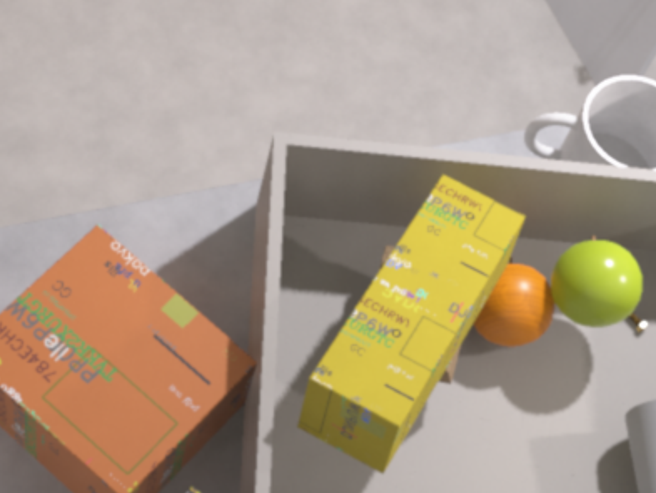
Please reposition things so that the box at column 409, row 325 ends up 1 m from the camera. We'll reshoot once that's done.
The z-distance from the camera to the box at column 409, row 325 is 1.189 m.
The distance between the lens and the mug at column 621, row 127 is 1.445 m.
